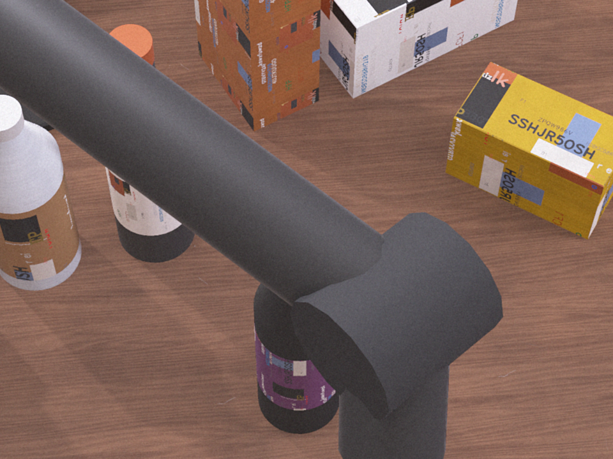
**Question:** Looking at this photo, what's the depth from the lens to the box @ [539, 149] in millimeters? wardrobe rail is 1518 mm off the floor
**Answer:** Looks like 1143 mm.

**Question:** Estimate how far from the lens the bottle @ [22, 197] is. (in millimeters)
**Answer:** It's roughly 1056 mm from the lens.

